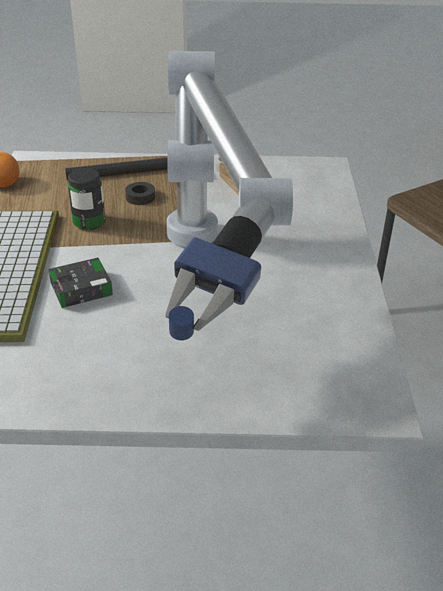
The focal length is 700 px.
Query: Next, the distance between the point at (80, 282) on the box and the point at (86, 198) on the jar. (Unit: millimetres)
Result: 198
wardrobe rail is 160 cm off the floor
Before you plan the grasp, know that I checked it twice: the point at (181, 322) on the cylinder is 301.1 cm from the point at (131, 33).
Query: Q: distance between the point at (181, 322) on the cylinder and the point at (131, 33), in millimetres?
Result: 3011
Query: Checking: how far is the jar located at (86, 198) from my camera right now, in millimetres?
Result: 1252
